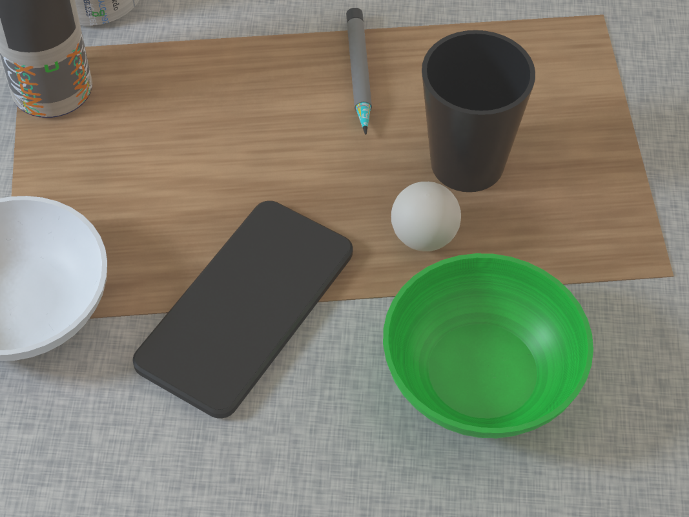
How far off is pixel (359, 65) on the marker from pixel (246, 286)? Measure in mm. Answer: 185 mm.
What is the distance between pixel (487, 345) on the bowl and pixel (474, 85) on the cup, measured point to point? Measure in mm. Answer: 167 mm.
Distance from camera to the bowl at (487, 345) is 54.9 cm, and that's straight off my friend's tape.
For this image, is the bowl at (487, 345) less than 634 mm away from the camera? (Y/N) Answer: Y.
